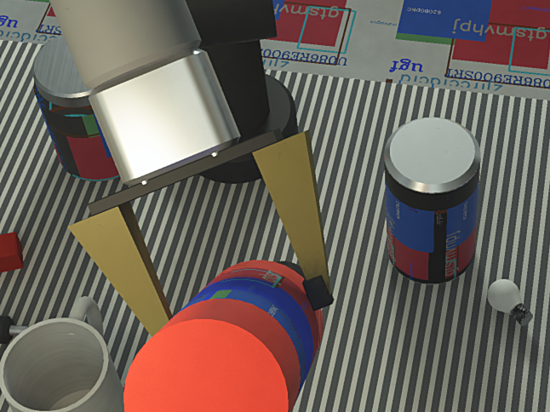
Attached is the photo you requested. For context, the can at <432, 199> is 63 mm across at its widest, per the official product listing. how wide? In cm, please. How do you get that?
True size = 6.3 cm (from the question)
No estimate is needed, so the answer is 6.3 cm.
